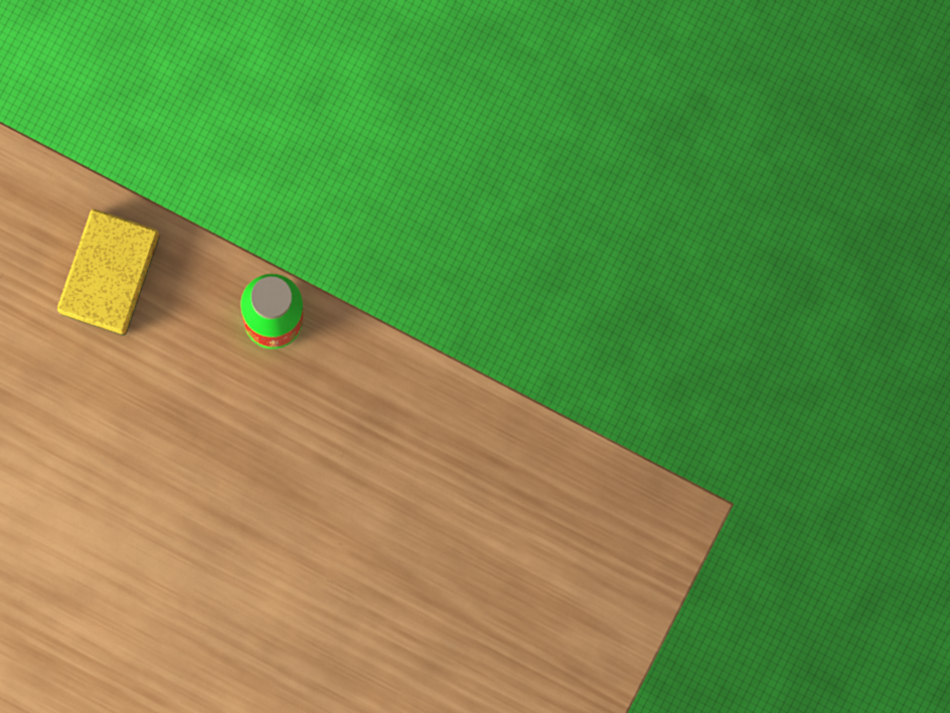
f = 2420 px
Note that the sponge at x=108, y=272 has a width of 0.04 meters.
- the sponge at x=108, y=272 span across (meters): 0.04
